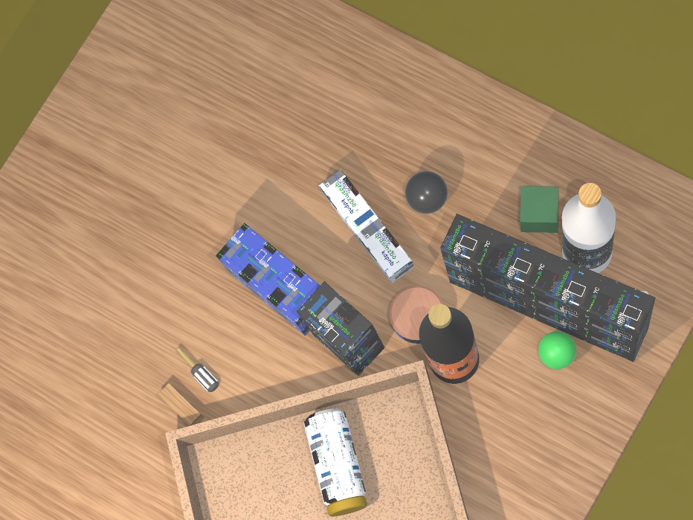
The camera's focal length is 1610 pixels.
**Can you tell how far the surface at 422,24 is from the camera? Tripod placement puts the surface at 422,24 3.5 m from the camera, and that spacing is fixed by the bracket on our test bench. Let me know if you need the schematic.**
3.5 m

